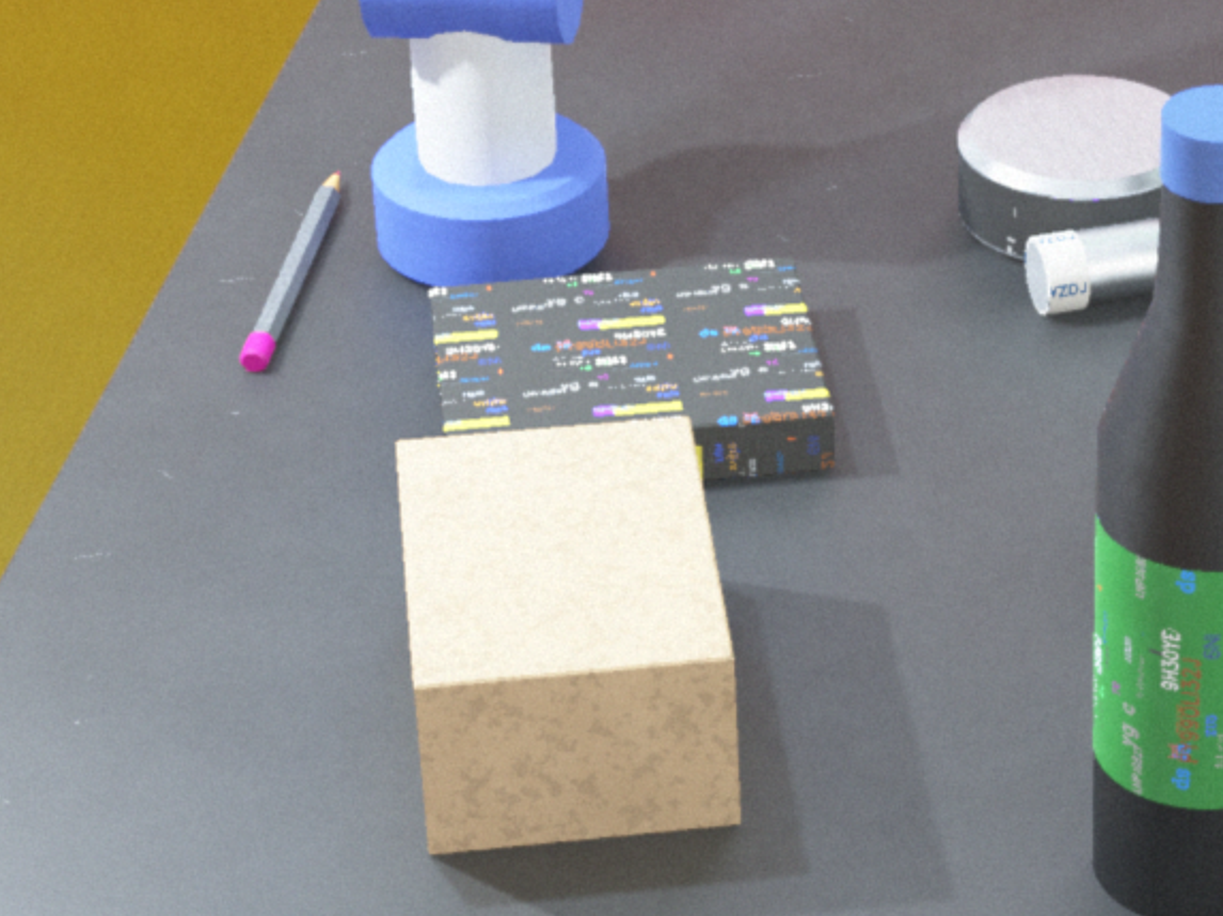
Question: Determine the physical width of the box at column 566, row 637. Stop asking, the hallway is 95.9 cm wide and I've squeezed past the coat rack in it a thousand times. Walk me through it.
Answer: Depth ≈ 117.3 cm
Edge pixels: (412, 648), (727, 621)
Apparent size = √((727 − 412)² + (648 − 621)²) = 316 px
Focal length ≈ 4300 px
Actual size = depth × apparent size / focal length = 117.3 × 316 / 4300 = 8.6 cm
